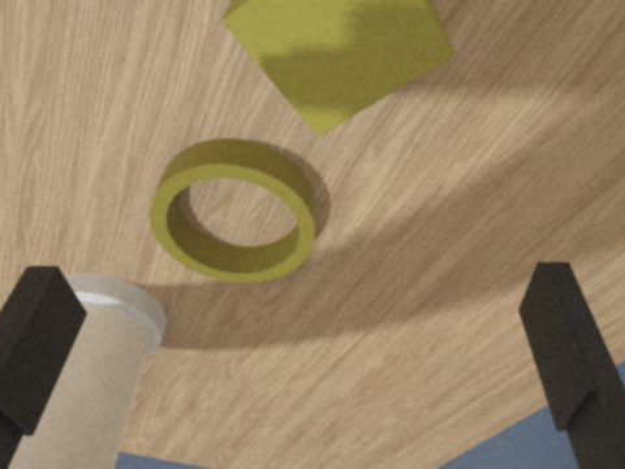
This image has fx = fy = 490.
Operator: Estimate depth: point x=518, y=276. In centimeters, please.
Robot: 34.1 centimeters.
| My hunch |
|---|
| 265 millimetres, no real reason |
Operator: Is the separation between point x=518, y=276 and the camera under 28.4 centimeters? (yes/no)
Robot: No.
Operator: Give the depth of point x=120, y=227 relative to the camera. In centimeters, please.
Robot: 32.2 centimeters.
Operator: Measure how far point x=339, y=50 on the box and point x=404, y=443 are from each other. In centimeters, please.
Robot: 48.2 centimeters.
